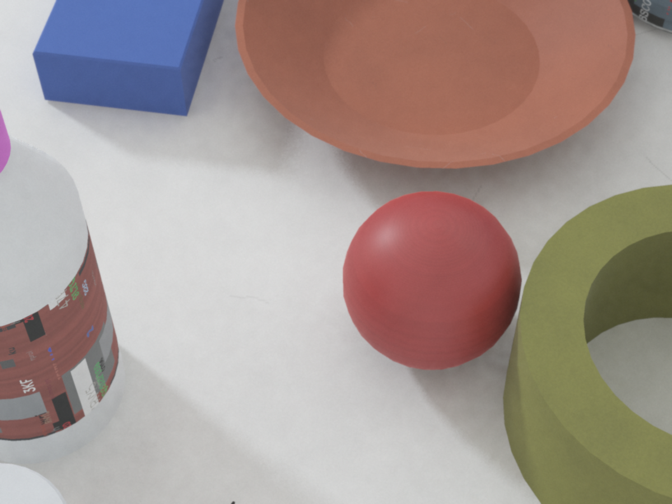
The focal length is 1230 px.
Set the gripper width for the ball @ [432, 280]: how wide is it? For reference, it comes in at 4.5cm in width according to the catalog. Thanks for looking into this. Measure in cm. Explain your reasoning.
True size = 4.5 cm (from the question)
So the width is 4.5 cm.
